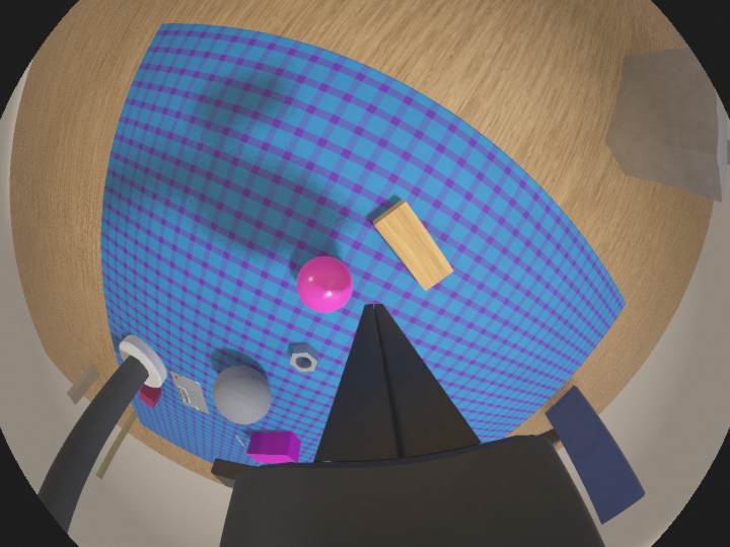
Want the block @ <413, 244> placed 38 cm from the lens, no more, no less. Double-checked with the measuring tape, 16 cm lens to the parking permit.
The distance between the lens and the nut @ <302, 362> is 24 cm.
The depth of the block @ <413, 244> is 18 cm.
